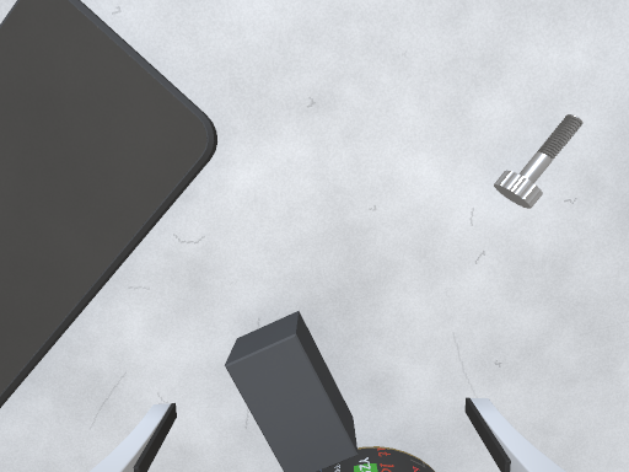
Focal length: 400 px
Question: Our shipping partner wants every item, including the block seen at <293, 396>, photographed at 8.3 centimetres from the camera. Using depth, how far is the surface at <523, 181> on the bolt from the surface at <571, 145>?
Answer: 2.9 centimetres.

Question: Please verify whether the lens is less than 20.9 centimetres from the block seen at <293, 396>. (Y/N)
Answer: Y.

